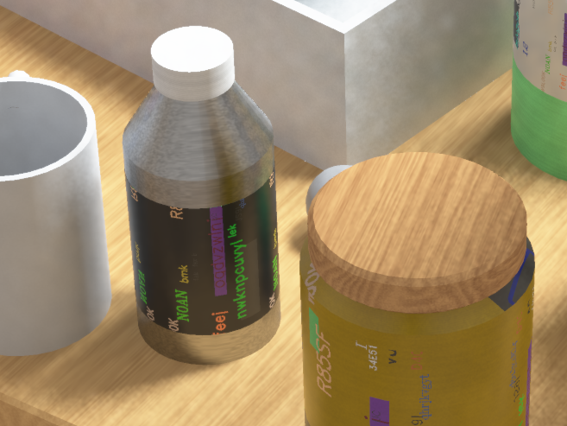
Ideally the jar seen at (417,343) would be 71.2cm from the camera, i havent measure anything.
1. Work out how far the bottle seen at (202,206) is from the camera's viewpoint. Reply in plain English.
The camera is separated from the bottle seen at (202,206) by 91.8cm.
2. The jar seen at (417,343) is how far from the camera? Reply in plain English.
Relative to the camera, the jar seen at (417,343) sits at a depth of 82.4cm.
